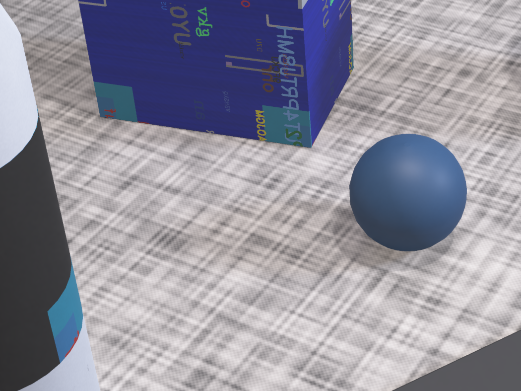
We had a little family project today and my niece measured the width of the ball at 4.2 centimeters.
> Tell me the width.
4.2 centimeters
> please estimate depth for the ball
around 44.9 centimeters
